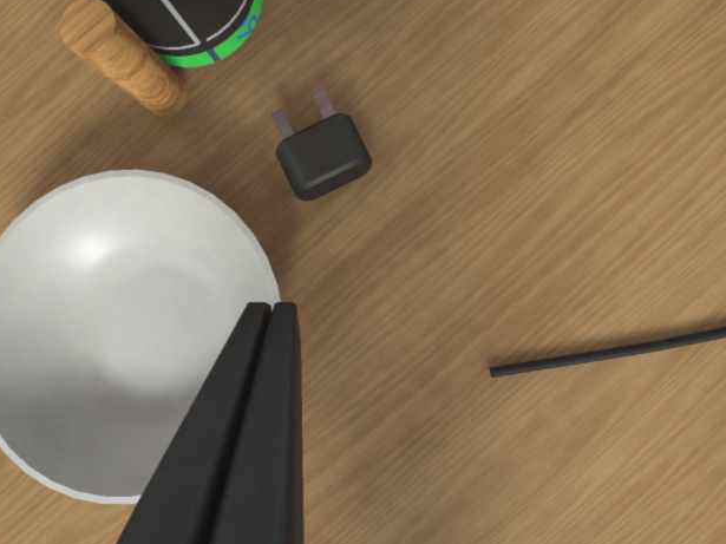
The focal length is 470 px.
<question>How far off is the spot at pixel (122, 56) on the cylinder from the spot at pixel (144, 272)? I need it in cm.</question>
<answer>10 centimeters</answer>
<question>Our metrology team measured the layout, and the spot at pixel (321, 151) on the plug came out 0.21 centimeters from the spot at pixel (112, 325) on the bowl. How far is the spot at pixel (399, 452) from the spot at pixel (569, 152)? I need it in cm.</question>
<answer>16.6 centimeters</answer>
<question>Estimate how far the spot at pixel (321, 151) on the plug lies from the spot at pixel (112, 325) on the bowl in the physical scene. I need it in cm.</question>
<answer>That 0.21 centimeters doesn't fit this picture. I'd estimate 13.6 centimeters.</answer>
